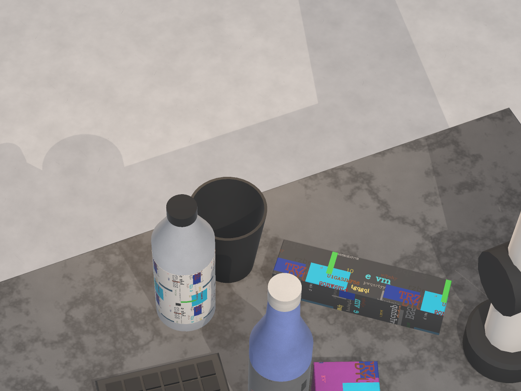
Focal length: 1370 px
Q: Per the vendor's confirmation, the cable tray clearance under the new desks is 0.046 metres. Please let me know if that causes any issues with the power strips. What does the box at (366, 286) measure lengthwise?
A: 0.18 metres
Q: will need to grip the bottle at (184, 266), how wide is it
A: 0.06 metres
